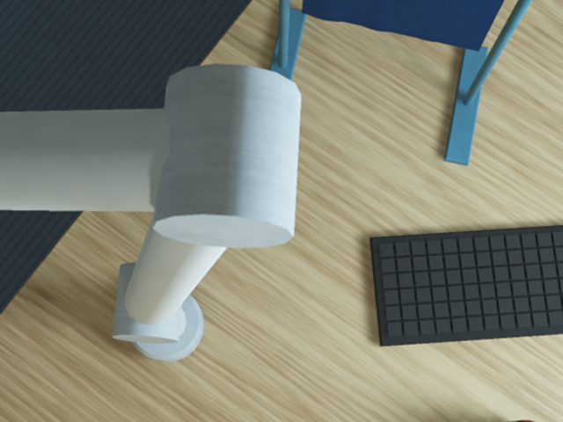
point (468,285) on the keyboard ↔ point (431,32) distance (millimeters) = 306
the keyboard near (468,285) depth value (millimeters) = 1053
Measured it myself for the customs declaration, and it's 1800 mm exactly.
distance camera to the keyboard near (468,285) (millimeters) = 1800
